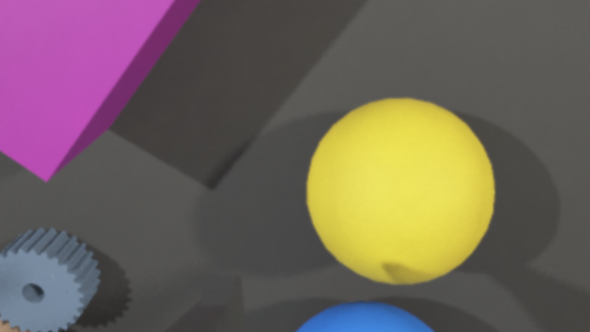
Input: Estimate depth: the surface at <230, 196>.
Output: 220 mm
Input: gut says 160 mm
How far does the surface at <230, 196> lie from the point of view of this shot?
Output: 220 mm
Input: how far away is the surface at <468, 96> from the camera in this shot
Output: 199 mm
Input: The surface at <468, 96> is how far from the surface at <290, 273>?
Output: 94 mm
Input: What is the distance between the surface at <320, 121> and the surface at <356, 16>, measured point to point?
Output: 38 mm
